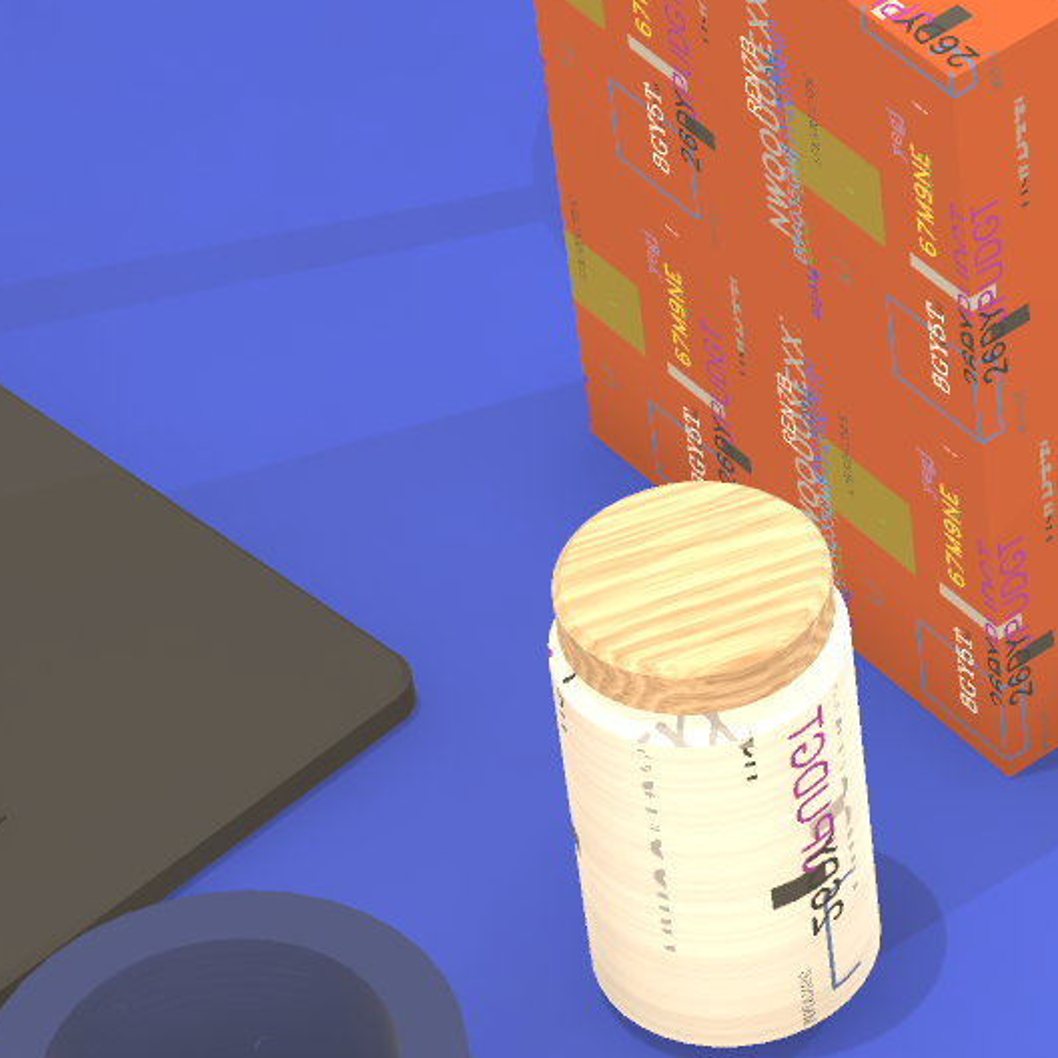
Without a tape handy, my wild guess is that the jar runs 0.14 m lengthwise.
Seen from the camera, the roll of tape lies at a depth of 1.6 m.
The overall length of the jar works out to 0.13 m.
